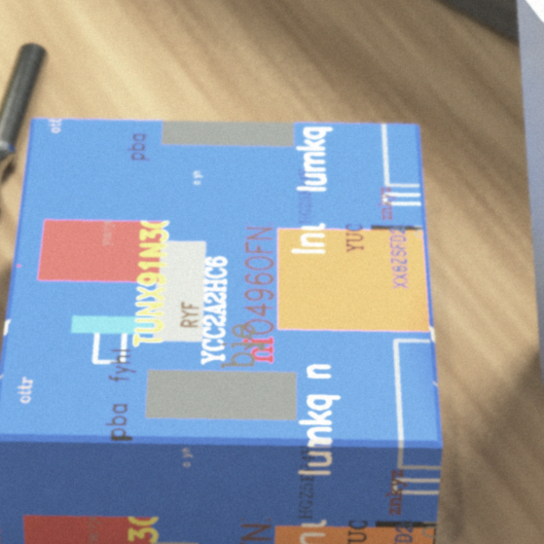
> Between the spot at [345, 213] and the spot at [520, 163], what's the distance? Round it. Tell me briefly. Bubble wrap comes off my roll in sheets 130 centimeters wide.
Estimated: 7 centimeters.
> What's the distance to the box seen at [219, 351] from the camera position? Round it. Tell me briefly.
Around 43 centimeters.
